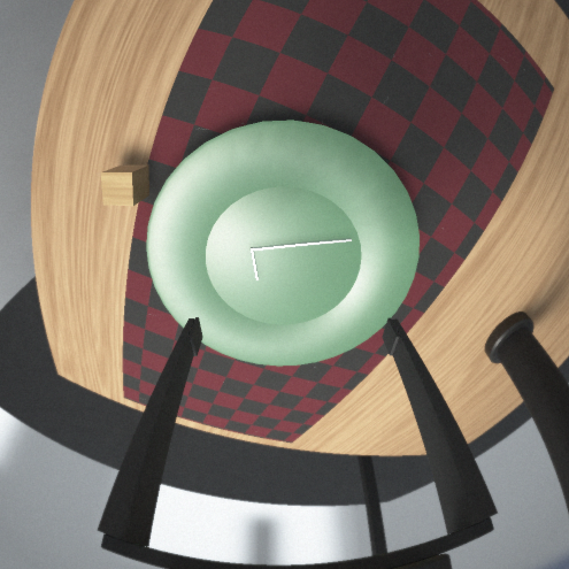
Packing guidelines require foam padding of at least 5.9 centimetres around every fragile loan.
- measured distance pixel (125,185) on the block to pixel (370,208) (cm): 19
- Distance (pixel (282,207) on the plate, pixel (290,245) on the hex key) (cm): 3
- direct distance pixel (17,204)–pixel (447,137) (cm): 69
